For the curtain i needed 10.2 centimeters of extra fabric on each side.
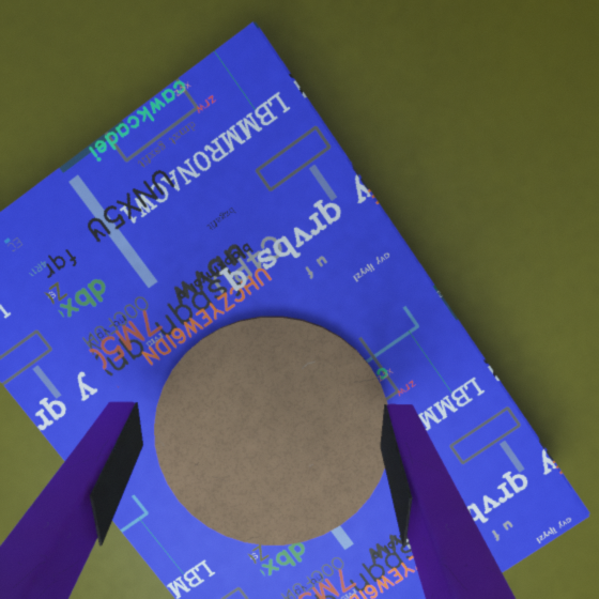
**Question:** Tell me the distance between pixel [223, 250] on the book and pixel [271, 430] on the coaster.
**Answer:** Around 6.9 centimeters

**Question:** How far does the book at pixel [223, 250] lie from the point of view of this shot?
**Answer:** Around 18.6 centimeters

